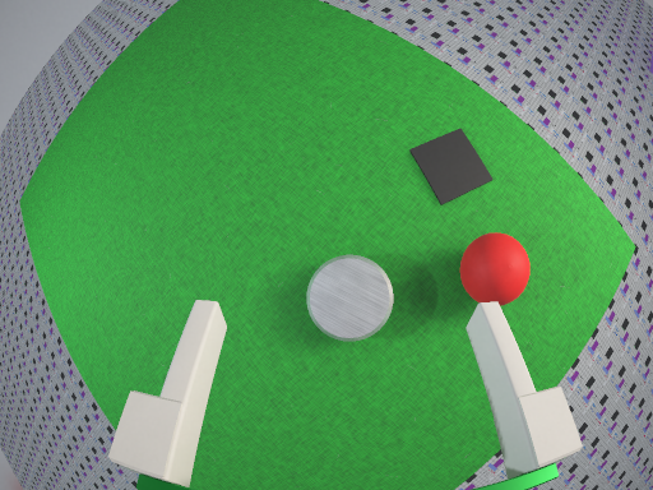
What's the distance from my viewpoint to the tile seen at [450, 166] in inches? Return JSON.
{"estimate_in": 12.4}

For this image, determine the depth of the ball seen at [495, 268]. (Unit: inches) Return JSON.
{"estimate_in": 9.1}

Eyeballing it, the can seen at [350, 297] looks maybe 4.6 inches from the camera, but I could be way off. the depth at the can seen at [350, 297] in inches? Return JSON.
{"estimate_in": 11.1}

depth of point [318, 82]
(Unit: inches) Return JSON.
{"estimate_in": 14.3}

